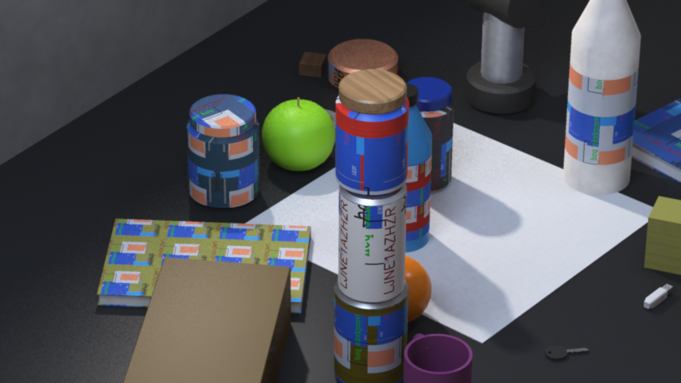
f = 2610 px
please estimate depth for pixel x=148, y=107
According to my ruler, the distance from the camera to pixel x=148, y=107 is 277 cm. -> The camera is 277 cm from pixel x=148, y=107.
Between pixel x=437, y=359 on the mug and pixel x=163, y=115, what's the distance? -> Straight line: 58 cm.
